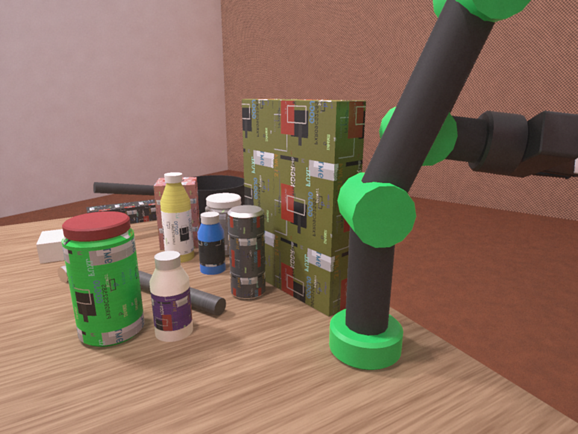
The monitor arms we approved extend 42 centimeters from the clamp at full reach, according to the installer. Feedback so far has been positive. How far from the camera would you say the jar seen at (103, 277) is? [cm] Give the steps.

Physical span ≈ 16.1 cm
Endpoints: (93, 212), (115, 344)
Span in pixels = √((115 − 93)² + (344 − 212)²) = 134 px
Focal length ≈ 400 px
Depth = focal length × physical span / span in pixels = 400 × 16.1 / 134 = 48.1 cm
